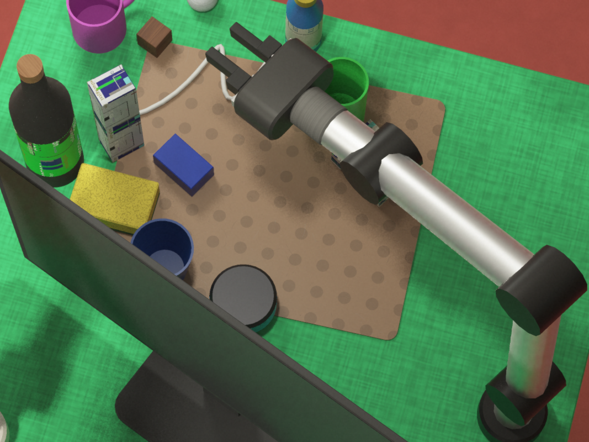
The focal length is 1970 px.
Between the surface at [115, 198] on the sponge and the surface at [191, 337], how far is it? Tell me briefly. Around 0.37 m.
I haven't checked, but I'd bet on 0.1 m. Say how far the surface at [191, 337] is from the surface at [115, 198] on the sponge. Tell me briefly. 0.37 m
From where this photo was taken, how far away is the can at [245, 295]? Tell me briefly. It's about 2.46 m away.
